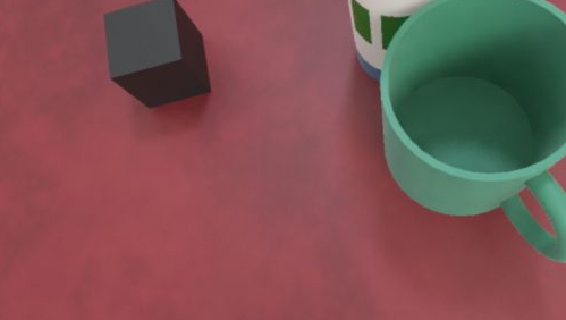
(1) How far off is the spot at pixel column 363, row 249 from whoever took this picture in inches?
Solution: 9.6
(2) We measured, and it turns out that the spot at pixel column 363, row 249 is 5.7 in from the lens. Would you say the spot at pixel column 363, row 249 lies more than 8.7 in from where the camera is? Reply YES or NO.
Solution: NO
